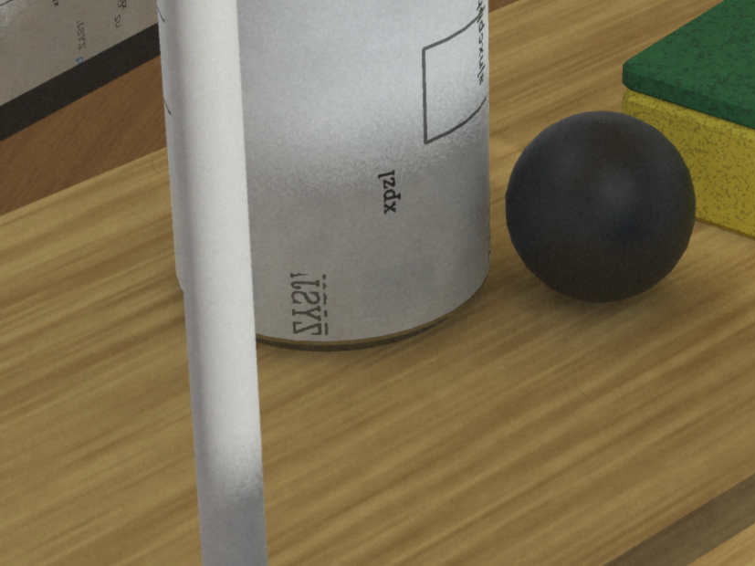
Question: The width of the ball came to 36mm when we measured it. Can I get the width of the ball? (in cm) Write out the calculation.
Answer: Real size ≈ 3.6 cm, as given
Answer: 3.6 cm
